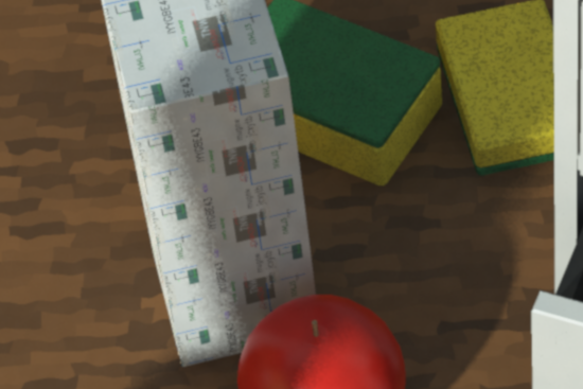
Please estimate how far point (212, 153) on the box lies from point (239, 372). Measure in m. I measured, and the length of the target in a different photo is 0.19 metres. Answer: 0.123
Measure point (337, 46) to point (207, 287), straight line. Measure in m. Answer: 0.182
